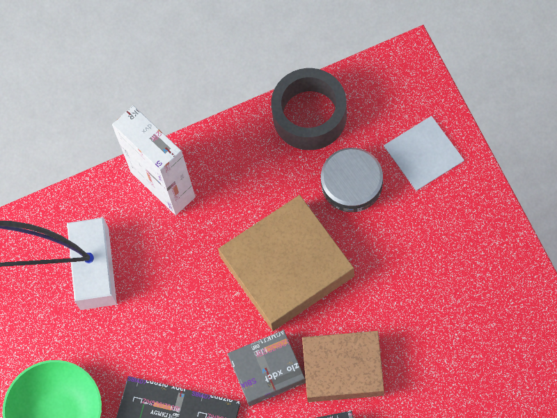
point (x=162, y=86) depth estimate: 3.14 m.
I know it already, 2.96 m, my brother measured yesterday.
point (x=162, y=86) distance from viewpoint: 2.96 m.
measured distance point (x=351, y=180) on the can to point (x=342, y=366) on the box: 0.24 m.
